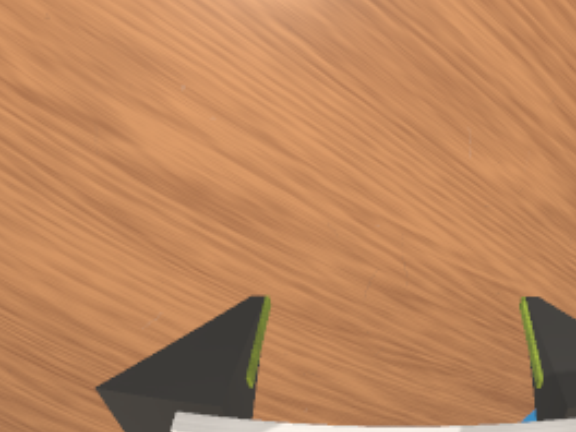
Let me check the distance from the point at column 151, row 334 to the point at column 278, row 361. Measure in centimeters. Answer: Looks like 8.2 cm.
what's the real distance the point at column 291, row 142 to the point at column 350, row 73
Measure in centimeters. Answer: roughly 4.5 cm
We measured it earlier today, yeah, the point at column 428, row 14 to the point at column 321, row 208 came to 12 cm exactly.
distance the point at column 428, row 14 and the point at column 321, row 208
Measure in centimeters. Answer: Using the given value, 12 cm.
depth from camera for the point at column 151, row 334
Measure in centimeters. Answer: 33.8 cm.
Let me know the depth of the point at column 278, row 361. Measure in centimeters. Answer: 36.1 cm.
